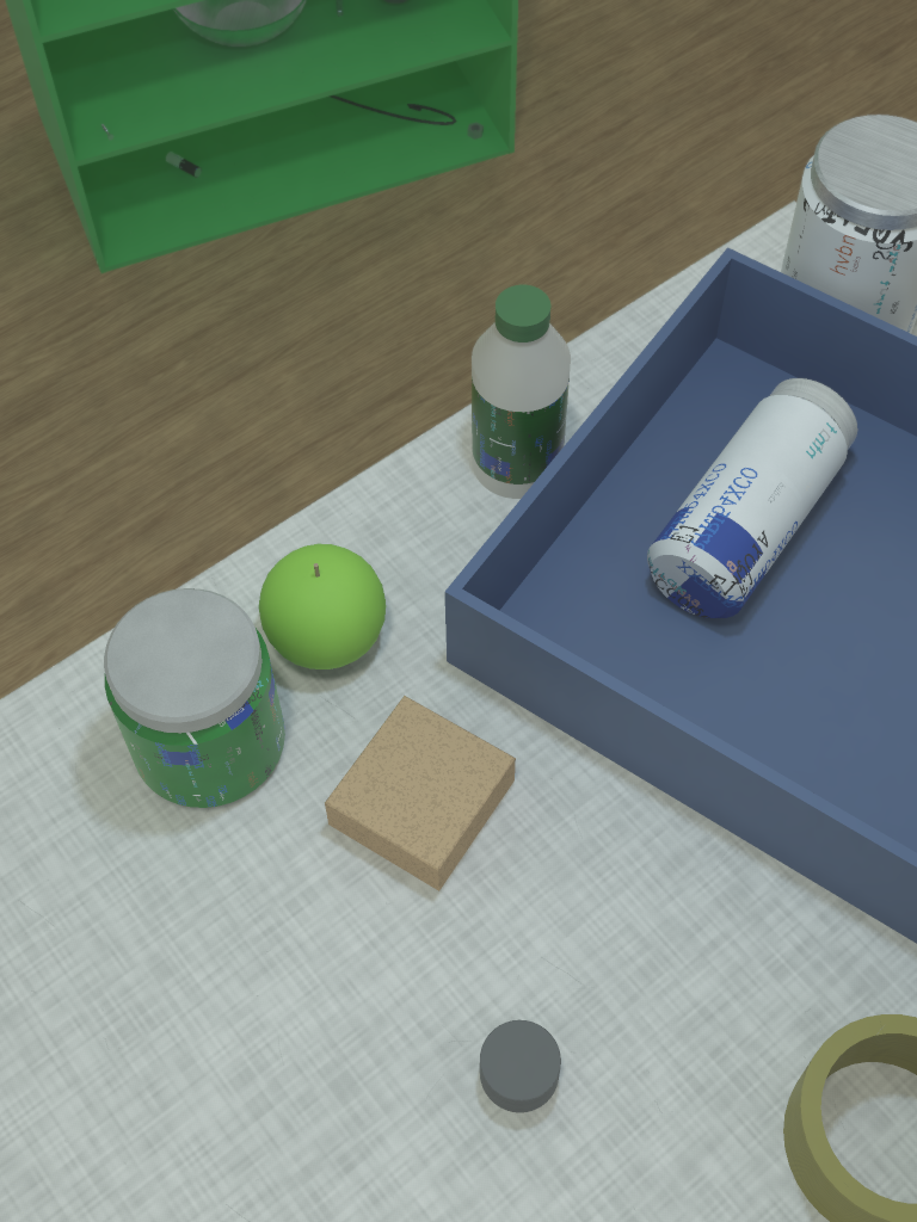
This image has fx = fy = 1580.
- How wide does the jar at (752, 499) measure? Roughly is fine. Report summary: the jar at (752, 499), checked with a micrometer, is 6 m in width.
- It looks closer to 6 cm, so I'd double-check that 6 m.
